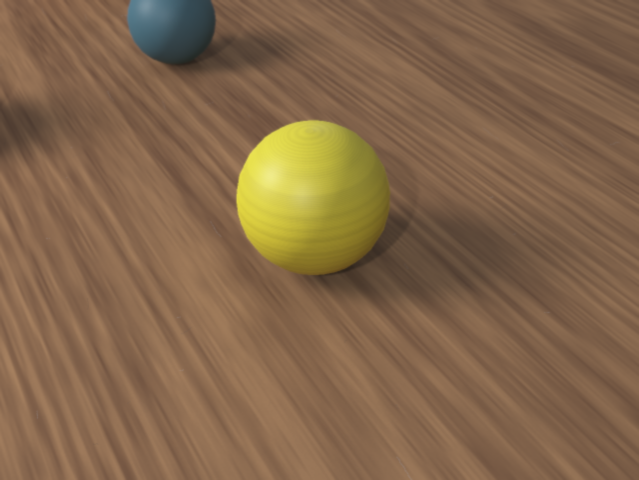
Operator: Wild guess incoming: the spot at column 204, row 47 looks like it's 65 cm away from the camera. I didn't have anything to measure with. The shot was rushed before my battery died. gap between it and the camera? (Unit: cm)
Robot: 54.4 cm
